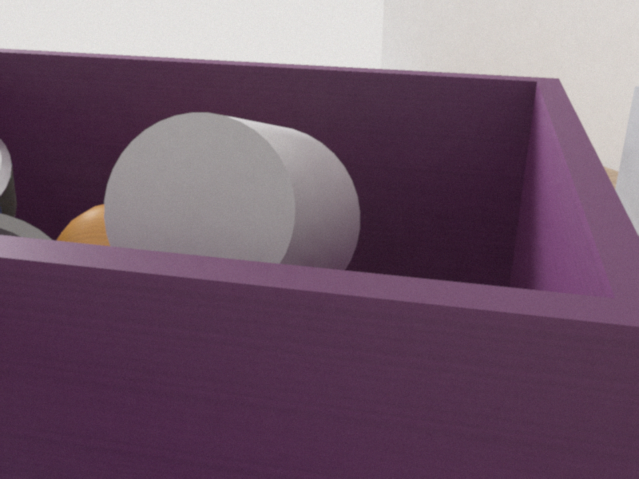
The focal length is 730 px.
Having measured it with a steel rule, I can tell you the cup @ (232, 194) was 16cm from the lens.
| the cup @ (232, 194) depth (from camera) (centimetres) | 16 |
